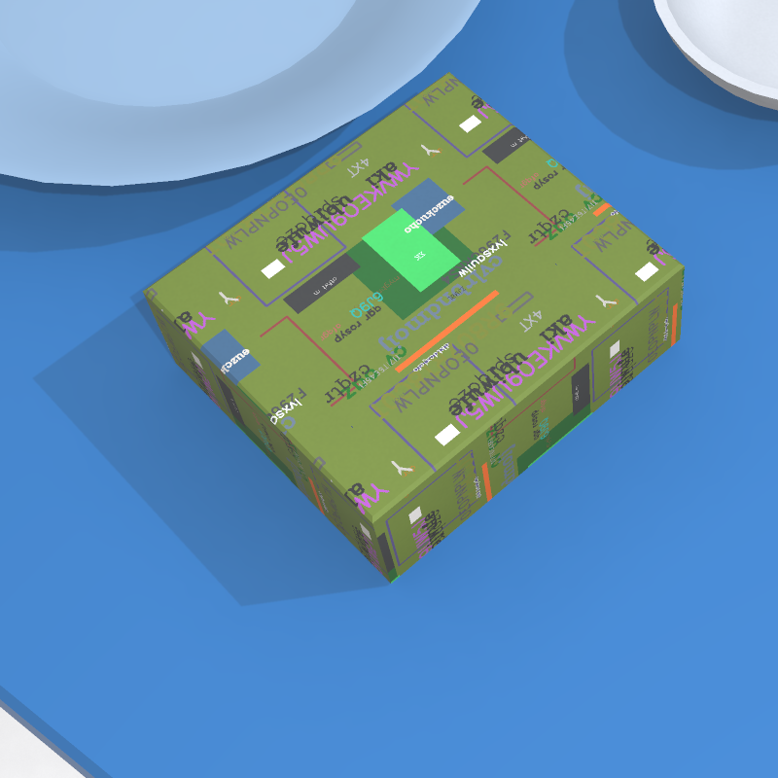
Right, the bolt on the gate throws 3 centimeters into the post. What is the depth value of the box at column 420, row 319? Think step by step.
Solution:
Physical size: about 8.9 cm
Endpoints: (256, 446), (575, 176)
Size in pixels = sqrt((575 - 256)^2 + (446 - 176)^2) = 418 px
Focal length: about 1620 px
Depth = focal length * physical size / size in pixels = 1620 * 8.9 / 418 = 34.5 cm
